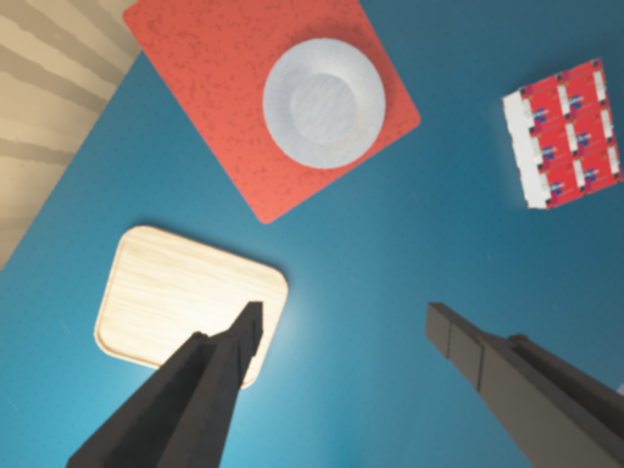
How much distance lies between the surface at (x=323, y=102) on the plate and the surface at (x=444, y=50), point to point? Just about 18.9 centimetres.
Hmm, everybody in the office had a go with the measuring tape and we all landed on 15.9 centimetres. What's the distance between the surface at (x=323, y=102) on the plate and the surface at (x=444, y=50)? I get 15.9 centimetres.
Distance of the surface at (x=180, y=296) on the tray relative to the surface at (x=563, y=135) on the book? 50.6 centimetres
